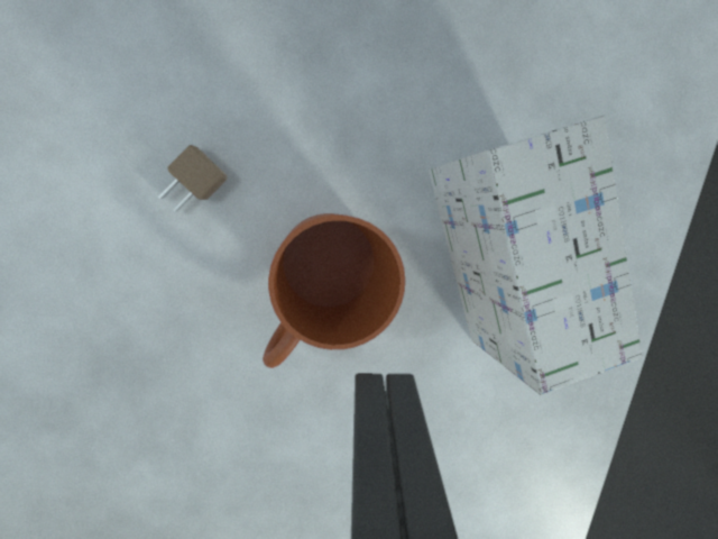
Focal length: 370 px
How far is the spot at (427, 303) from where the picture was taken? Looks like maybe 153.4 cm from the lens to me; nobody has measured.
31.1 cm.
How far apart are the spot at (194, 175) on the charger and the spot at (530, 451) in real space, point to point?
37.2 cm.
